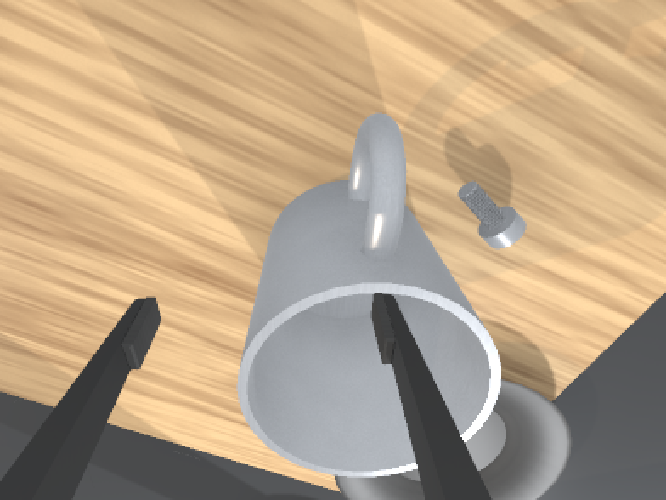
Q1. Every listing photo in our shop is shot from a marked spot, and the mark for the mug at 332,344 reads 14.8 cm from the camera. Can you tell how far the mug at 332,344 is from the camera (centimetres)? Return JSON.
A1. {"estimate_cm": 14.8}

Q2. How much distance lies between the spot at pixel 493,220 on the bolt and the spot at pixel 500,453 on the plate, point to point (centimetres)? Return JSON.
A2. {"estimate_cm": 13.7}

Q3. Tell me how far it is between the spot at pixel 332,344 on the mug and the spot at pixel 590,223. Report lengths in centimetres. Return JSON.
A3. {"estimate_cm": 10.8}

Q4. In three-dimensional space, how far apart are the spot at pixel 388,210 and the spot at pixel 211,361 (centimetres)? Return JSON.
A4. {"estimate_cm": 13}

